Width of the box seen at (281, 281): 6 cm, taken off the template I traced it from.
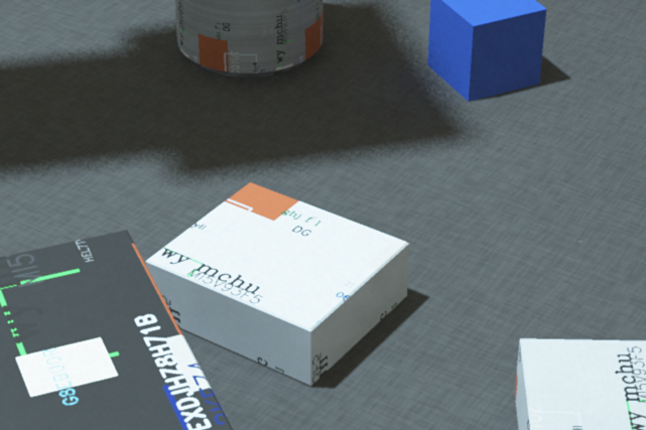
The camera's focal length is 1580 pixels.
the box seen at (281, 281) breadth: 6 cm
